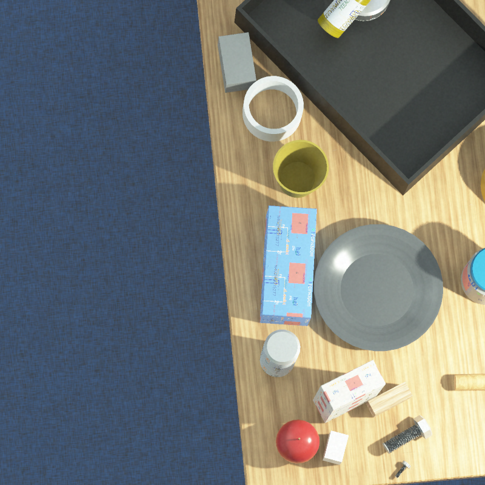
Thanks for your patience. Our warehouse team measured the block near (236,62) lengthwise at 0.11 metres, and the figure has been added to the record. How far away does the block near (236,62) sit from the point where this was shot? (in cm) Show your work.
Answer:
Physical size = 11.0 cm (given)
Endpoints: (232, 34), (241, 90)
Apparent size = √((241 − 232)² + (90 − 34)²) = 57 px
Focal length ≈ 2240 px
Distance from the camera = focal length × physical size / apparent size = 2240 × 11.0 / 57 = 432.3 cm
